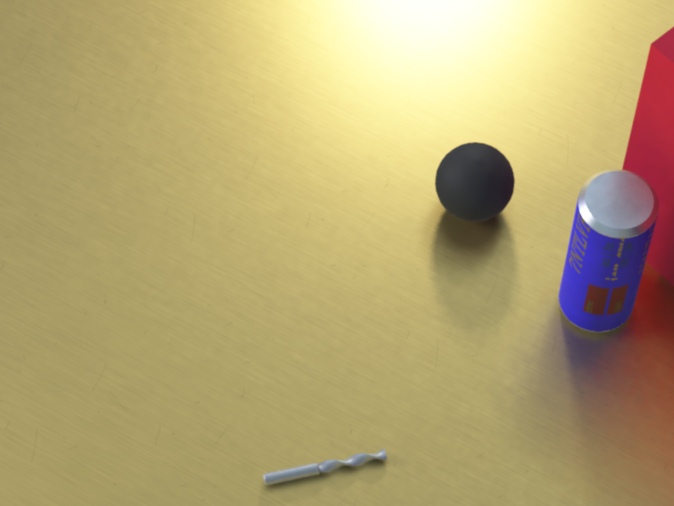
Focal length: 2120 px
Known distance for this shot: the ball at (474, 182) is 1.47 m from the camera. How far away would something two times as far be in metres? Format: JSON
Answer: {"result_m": 2.94}
